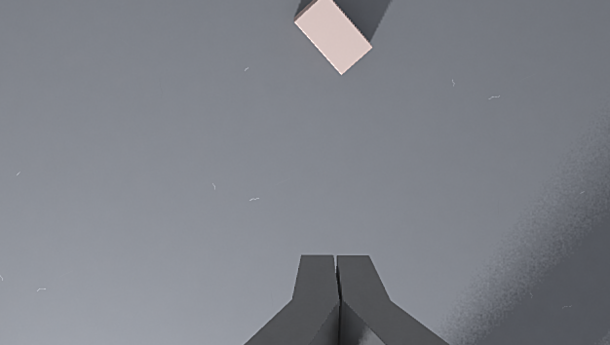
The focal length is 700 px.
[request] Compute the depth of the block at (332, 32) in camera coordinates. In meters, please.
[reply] 0.406 metres.
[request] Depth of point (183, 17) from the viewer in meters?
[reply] 0.414 metres.
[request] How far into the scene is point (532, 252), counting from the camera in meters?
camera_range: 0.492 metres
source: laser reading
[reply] 0.492 metres.
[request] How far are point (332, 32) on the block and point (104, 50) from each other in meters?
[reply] 0.141 metres.
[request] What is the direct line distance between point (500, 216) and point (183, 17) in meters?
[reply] 0.247 metres.
